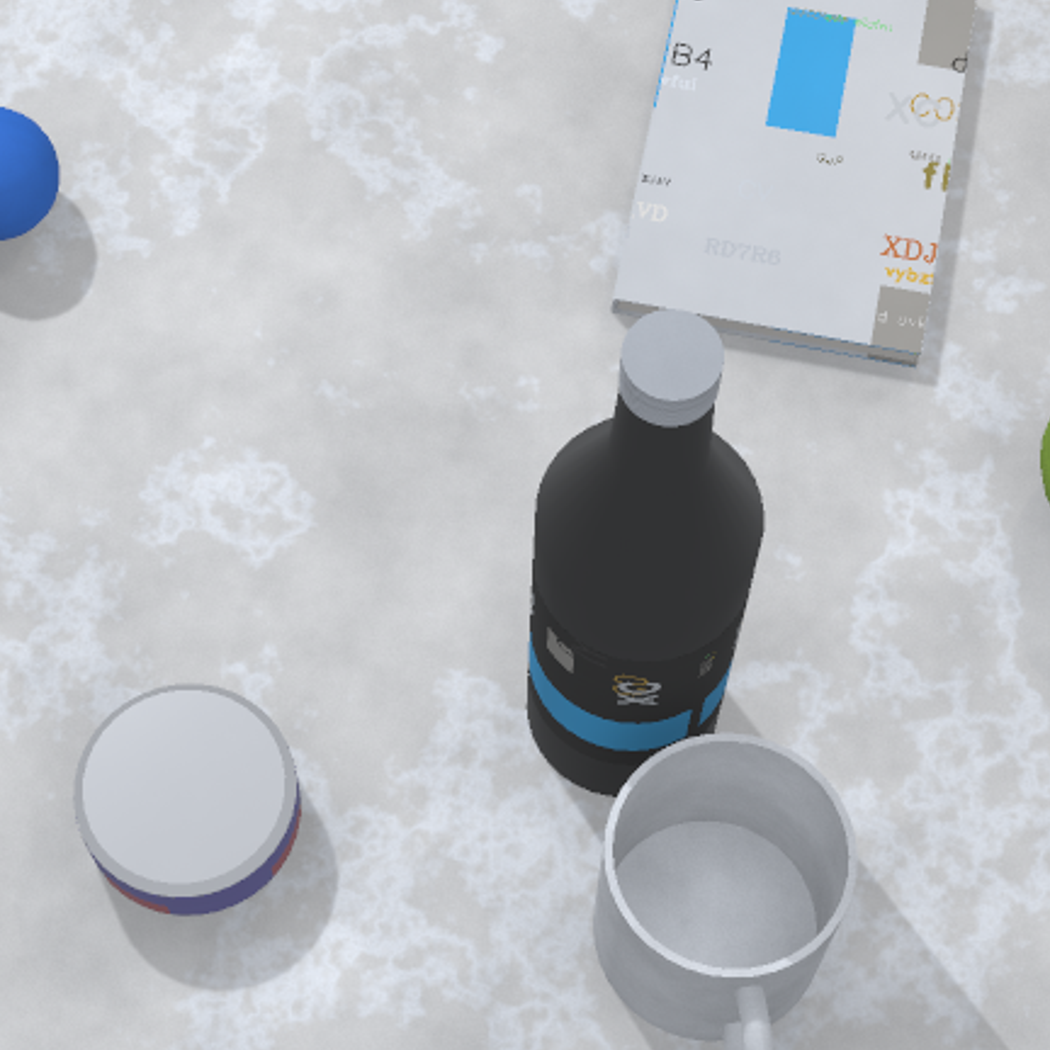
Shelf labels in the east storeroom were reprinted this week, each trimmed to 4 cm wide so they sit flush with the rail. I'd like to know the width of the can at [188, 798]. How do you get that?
Distance ≈ 97.0 cm
Endpoints: (88, 849), (288, 749)
Apparent size = √((288 - 88)² + (849 - 749)²) = 224 px
Focal length ≈ 2560 px
Real size = distance × apparent size / focal length = 97.0 × 224 / 2560 = 8.5 cm
